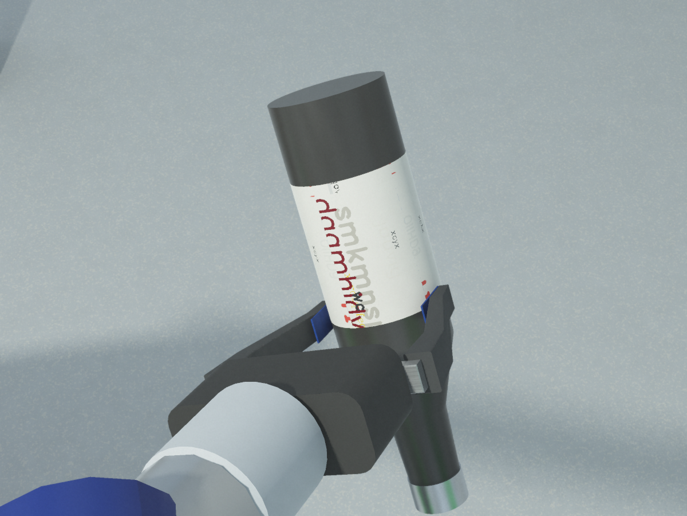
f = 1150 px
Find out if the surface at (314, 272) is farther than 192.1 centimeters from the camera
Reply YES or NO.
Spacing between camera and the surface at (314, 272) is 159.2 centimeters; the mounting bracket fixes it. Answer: NO
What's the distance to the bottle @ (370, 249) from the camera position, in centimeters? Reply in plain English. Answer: The camera is 40.6 centimeters from the bottle @ (370, 249).
